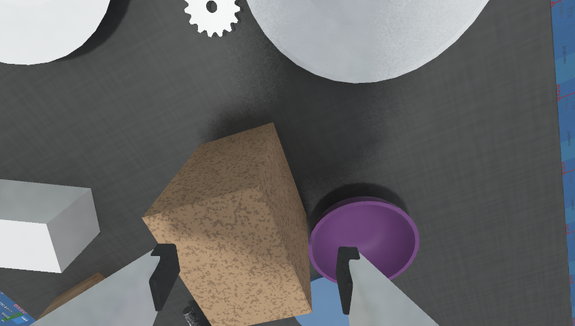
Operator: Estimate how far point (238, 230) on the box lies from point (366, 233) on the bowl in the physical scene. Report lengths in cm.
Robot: Measured in 3D, the distance from point (366, 233) on the bowl to point (238, 230) on the box is 14.6 cm.
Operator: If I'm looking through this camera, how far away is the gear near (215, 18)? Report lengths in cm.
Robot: The distance between the lens and the gear near (215, 18) is 17.6 cm.
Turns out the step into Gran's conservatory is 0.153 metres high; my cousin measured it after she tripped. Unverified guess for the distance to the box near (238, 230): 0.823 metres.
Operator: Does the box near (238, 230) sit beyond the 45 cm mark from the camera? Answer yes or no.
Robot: No
